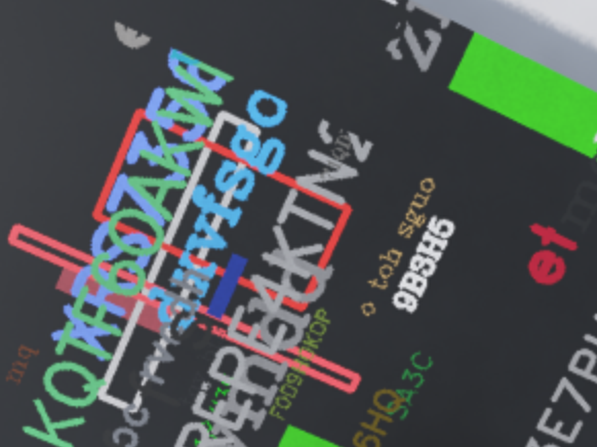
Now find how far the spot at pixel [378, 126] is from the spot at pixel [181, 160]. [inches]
Just about 1.3 in.
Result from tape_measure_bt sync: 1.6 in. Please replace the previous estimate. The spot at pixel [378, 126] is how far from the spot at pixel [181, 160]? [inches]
1.6 in, going by the figure you gave.
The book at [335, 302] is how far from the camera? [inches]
8.1 in.
